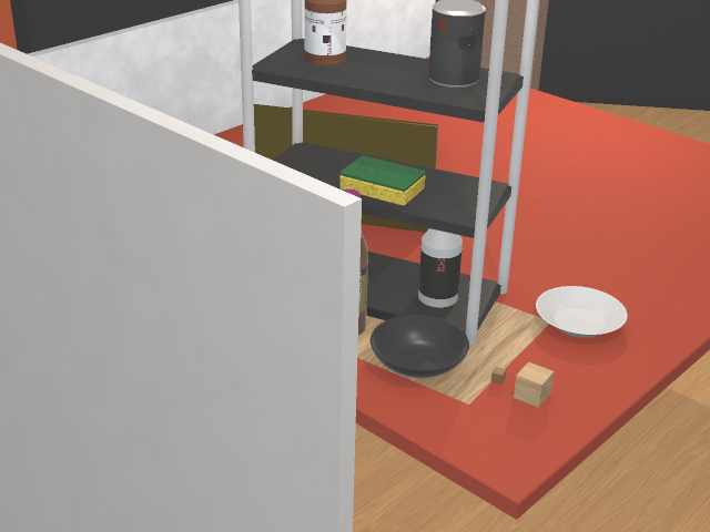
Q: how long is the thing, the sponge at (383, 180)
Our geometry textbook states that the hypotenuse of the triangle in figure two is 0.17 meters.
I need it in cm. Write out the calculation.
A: Distance ≈ 160.3 cm
Edges: (342, 170), (422, 190)
Size in the image = √((422 − 342)² + (190 − 170)²) = 82 px
Focal length ≈ 1050 px
Physical size = distance × size in the image ÷ focal length = 160.3 × 82 ÷ 1050 = 12.5 cm
